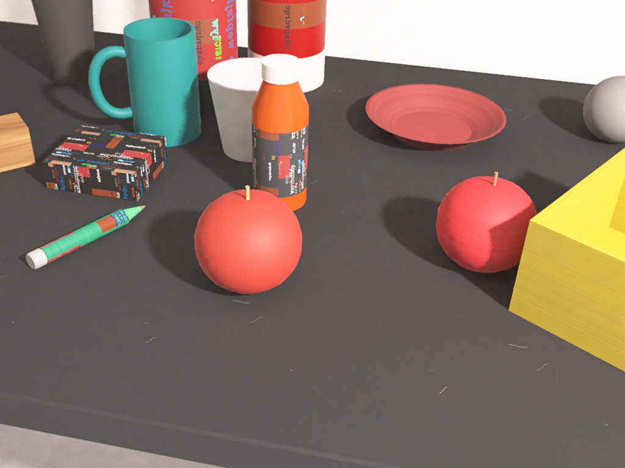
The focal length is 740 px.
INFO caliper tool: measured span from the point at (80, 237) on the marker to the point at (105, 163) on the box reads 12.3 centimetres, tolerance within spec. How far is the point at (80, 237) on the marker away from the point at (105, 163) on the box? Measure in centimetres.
12.3 centimetres.

